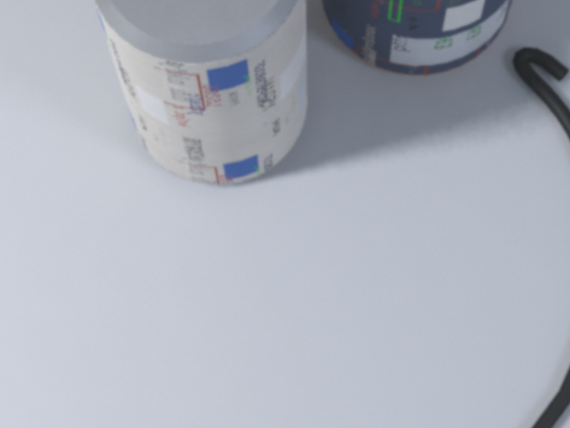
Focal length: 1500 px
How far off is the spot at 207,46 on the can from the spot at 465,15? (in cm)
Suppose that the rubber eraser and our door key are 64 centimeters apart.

11.7 centimeters

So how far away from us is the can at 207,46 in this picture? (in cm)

44.4 centimeters

